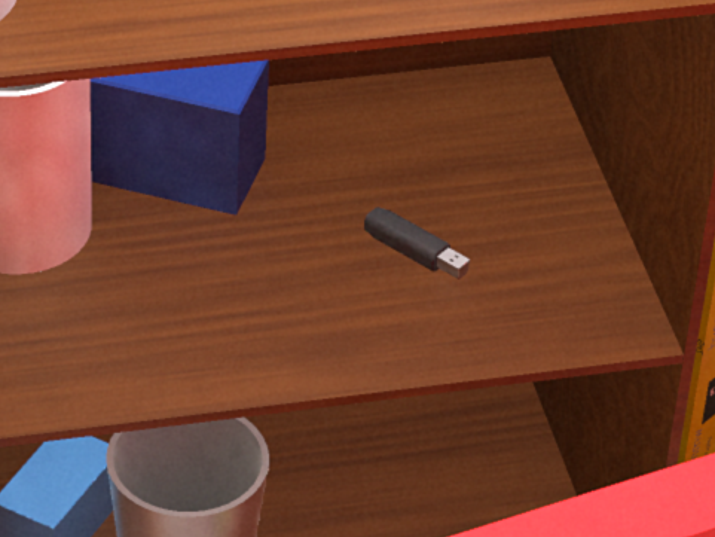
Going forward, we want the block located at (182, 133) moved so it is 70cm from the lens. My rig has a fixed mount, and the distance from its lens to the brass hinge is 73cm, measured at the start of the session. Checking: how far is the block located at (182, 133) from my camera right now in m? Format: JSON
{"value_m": 1.32}
